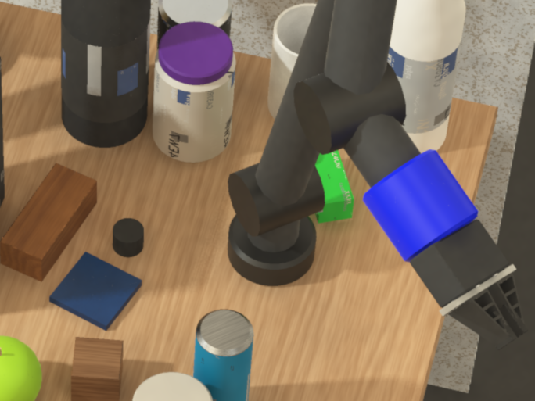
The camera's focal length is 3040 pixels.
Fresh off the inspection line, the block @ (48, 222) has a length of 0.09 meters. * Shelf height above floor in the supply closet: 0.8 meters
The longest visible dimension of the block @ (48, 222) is 0.09 meters.
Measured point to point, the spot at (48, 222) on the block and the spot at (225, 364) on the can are 0.22 meters apart.
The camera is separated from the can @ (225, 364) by 2.11 meters.
